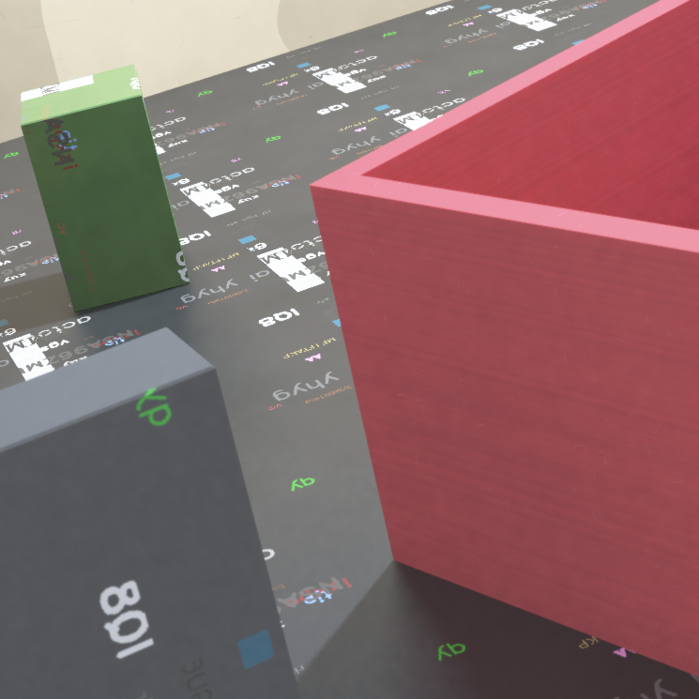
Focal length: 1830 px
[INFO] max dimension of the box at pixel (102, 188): 0.136 metres
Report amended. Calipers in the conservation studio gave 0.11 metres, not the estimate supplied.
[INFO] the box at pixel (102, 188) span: 0.11 metres
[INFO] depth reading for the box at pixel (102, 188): 0.865 metres
